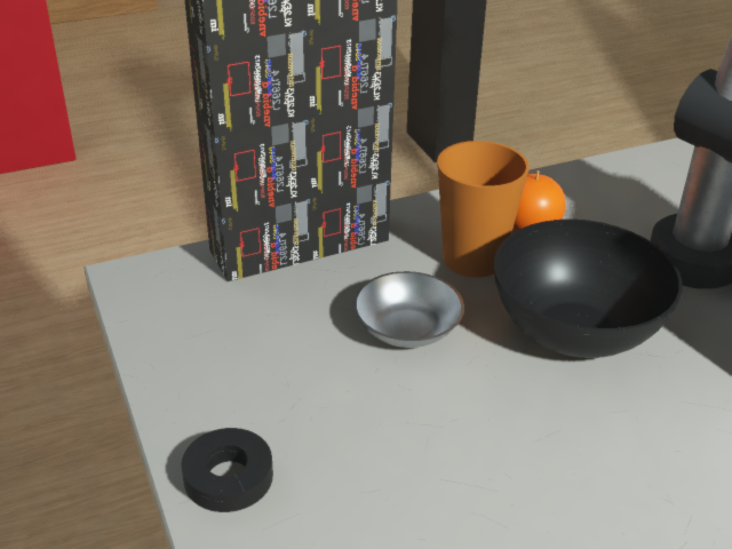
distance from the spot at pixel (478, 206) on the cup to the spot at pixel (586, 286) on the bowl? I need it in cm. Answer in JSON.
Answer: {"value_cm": 13.8}
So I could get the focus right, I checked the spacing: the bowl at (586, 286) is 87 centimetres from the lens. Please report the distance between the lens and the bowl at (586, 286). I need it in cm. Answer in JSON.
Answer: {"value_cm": 87}
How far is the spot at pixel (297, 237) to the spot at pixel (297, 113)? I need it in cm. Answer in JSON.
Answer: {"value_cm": 12.7}
